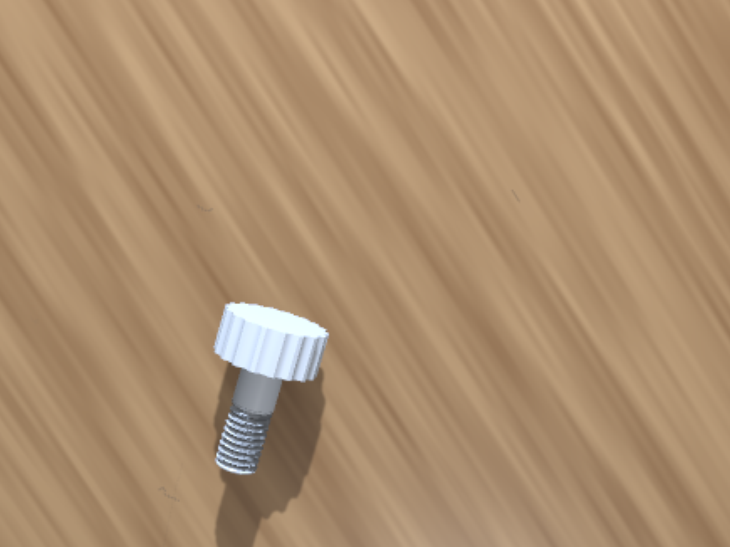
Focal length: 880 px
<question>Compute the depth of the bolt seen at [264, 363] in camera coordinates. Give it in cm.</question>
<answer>18.7 centimetres</answer>
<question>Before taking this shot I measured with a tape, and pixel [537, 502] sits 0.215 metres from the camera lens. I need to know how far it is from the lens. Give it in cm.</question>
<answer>21.5 centimetres</answer>
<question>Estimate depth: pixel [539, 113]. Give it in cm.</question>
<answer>20.4 centimetres</answer>
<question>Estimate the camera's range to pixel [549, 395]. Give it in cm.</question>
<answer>21.2 centimetres</answer>
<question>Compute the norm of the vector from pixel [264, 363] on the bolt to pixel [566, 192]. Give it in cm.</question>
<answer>8 centimetres</answer>
